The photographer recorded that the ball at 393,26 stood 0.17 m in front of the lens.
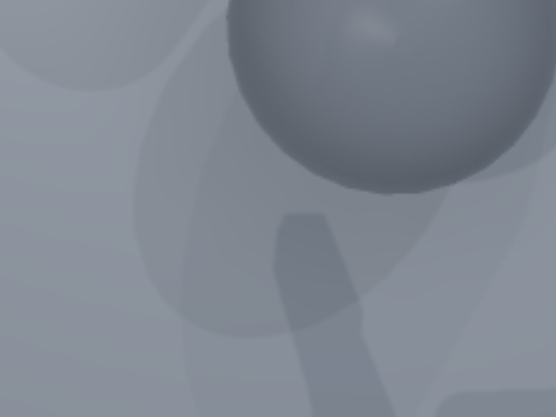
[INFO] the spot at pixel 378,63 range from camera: 0.172 m
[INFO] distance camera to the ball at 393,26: 0.17 m
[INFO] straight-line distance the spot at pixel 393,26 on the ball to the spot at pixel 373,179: 0.032 m
